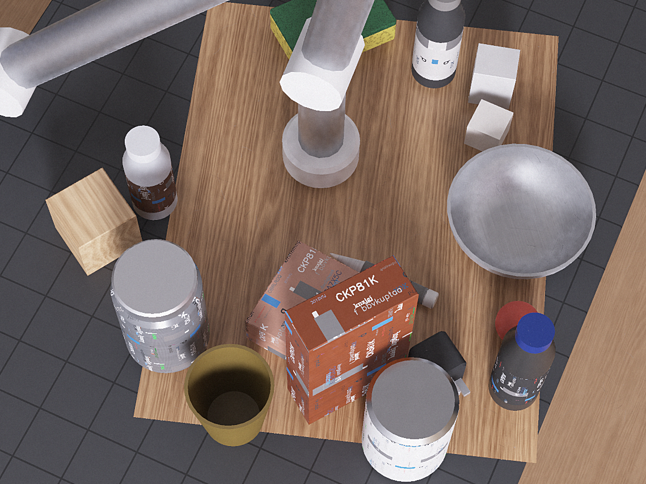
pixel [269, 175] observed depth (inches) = 52.3
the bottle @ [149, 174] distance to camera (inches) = 48.5
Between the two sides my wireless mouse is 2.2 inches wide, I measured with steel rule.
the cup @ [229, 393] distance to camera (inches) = 48.4
